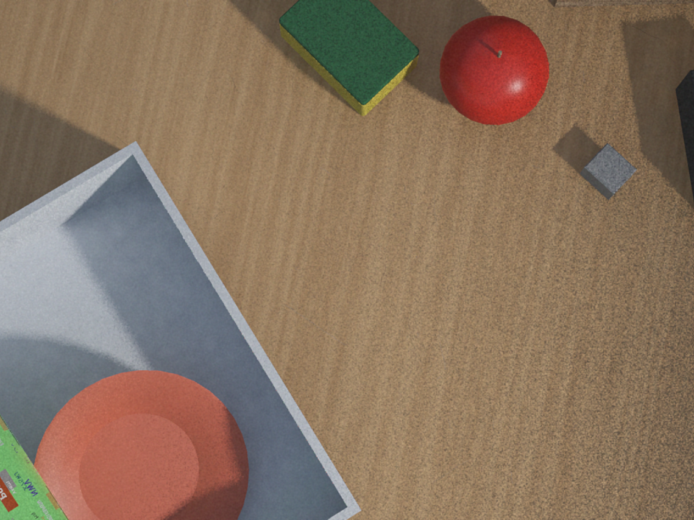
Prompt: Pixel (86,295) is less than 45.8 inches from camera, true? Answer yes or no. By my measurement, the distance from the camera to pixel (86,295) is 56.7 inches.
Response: no

